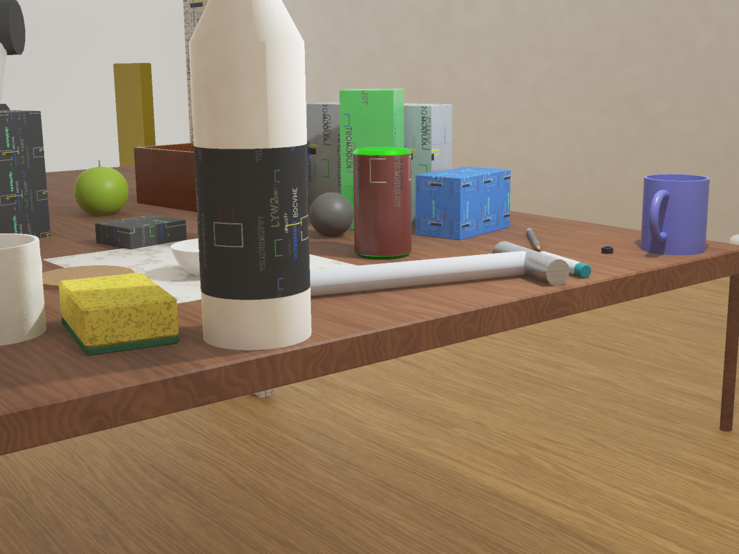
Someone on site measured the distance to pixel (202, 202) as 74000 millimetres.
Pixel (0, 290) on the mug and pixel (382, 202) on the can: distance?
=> 448 millimetres
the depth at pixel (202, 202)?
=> I think there's been a mix-up: it looks like 749 millimetres, not 74000 millimetres.
